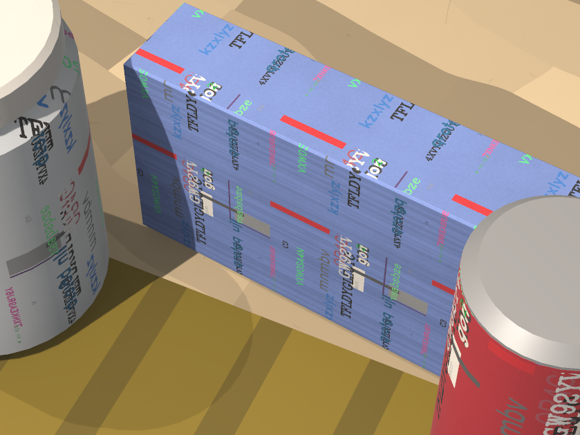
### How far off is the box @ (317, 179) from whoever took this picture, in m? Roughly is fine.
0.43 metres.

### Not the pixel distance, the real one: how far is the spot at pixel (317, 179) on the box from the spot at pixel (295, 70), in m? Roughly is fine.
0.04 metres.

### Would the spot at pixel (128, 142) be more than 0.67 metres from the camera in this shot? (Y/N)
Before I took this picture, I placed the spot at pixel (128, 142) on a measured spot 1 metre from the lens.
Y.

